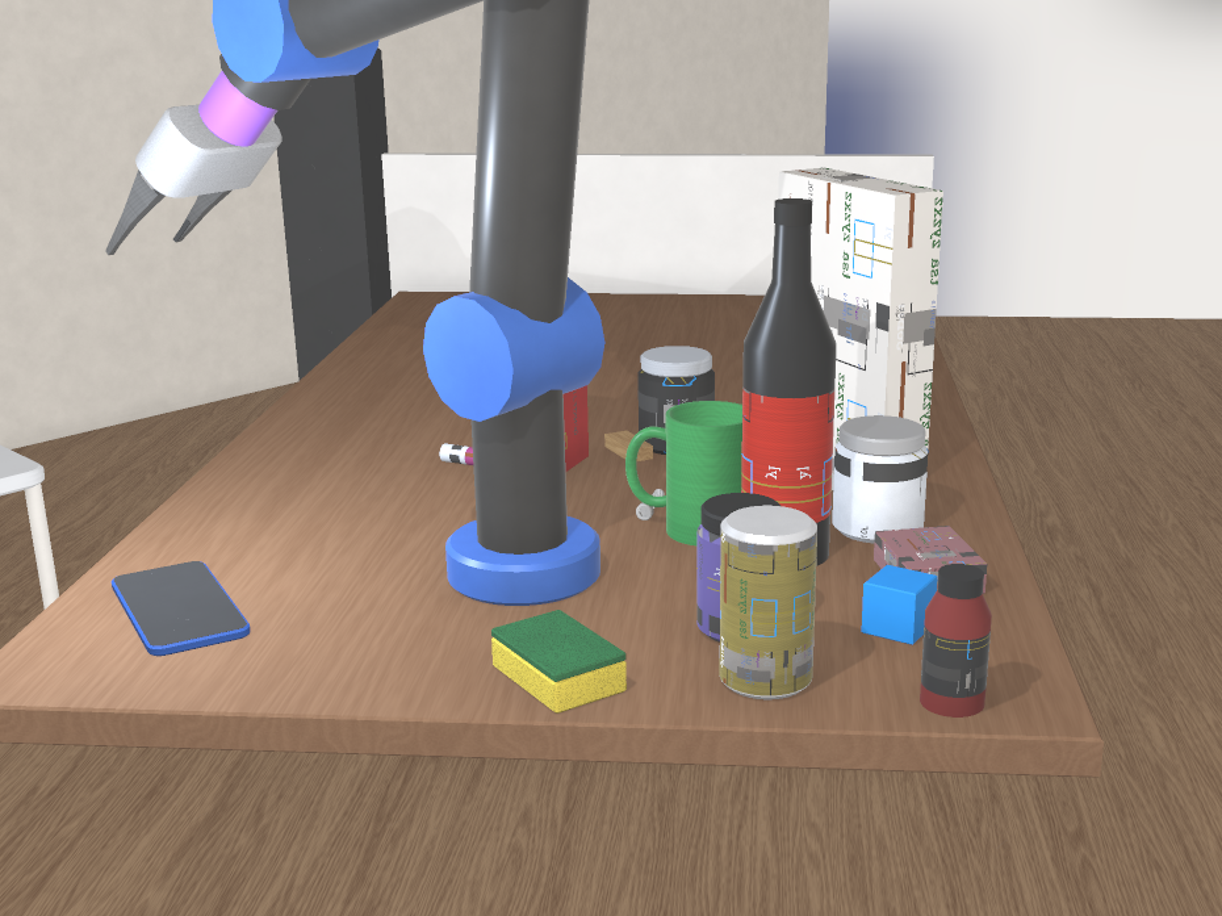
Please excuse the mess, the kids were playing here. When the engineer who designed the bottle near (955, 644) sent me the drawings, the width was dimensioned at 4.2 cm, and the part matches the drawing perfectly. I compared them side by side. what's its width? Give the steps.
Real size = 4.2 cm (your figure)
There's nothing to calculate: the width is 4.2 cm.
